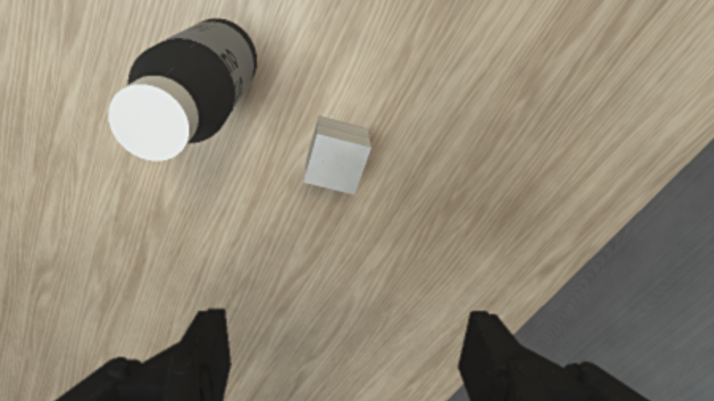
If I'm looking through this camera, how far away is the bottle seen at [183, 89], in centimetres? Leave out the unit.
15.8
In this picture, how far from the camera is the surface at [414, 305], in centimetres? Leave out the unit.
36.8
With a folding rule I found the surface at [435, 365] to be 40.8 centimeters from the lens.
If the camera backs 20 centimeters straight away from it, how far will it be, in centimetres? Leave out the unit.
60.8
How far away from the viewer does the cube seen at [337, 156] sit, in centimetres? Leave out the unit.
25.8
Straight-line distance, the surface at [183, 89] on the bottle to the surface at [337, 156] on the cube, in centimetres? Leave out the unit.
11.5
